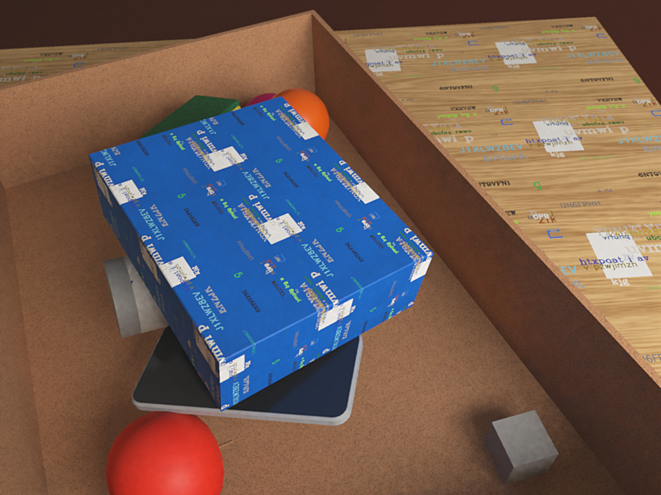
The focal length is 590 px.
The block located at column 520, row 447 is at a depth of 423 mm.
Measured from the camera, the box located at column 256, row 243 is 388 mm away.
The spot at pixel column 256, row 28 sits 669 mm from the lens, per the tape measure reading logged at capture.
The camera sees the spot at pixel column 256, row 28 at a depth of 669 mm.
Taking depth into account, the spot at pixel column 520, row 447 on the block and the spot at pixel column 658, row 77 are 2197 mm apart.
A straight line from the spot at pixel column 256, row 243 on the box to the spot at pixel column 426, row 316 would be 216 mm long.
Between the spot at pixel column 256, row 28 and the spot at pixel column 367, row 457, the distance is 478 mm.
